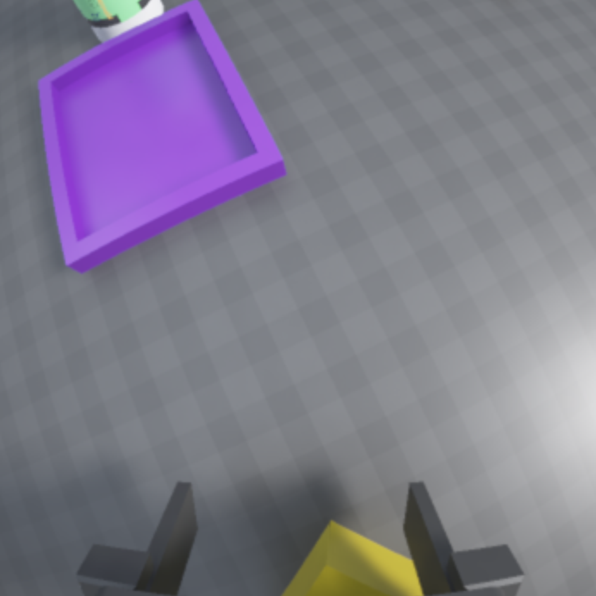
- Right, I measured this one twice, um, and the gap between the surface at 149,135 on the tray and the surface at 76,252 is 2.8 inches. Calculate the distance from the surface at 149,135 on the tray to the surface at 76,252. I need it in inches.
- 2.8 inches
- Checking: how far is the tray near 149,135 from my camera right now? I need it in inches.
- 8.1 inches
